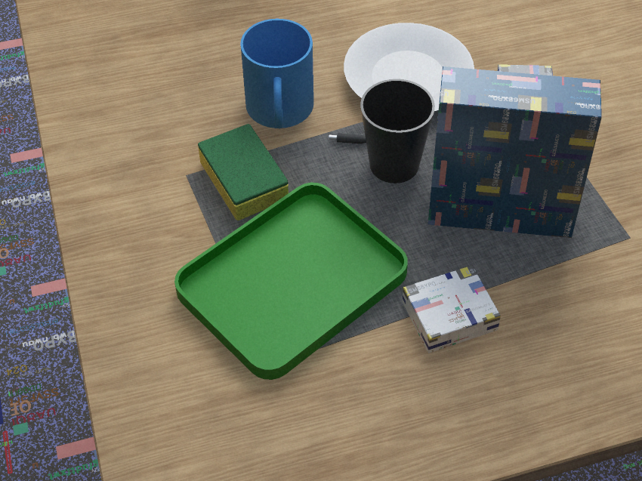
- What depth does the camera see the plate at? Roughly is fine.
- 156 centimeters from the camera.
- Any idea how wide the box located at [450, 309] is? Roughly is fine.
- Probably around 9 centimeters.
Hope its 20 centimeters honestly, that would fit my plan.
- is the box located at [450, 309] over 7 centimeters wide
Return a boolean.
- True
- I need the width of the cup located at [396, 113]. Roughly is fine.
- roughly 8 centimeters
